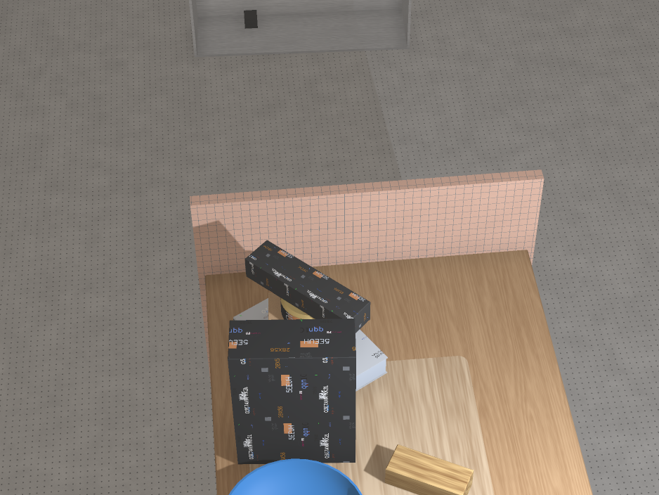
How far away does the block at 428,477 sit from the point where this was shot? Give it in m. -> 1.89
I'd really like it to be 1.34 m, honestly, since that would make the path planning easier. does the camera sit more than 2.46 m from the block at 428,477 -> No
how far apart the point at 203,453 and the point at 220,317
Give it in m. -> 0.8
